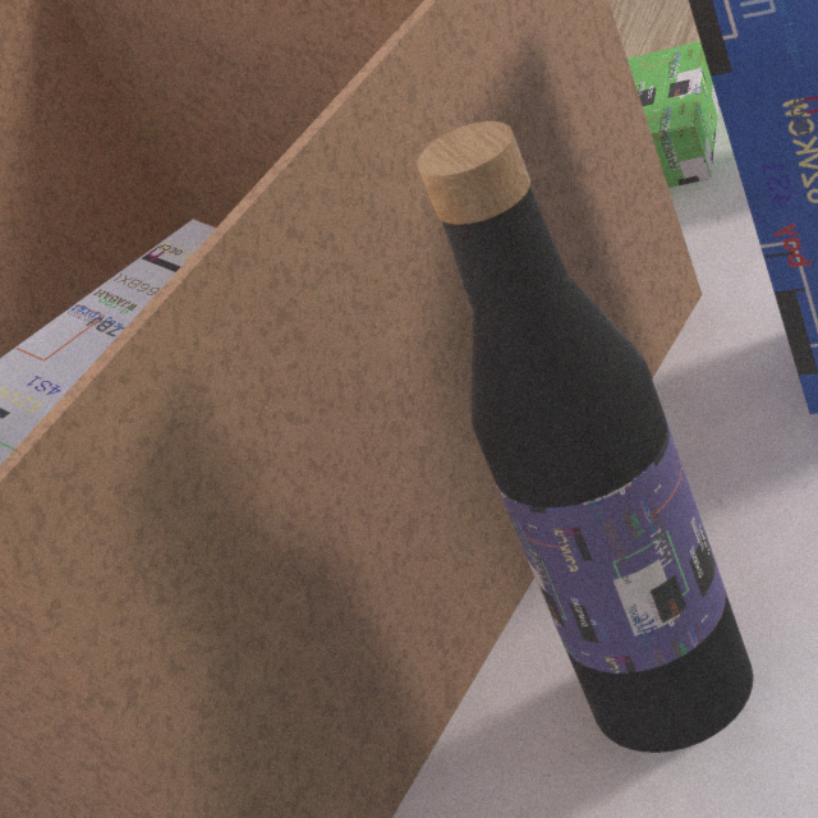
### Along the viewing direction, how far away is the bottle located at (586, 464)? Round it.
around 58 cm

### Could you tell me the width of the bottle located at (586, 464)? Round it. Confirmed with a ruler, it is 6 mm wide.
6 mm can't be right. It looks like about 6 cm.

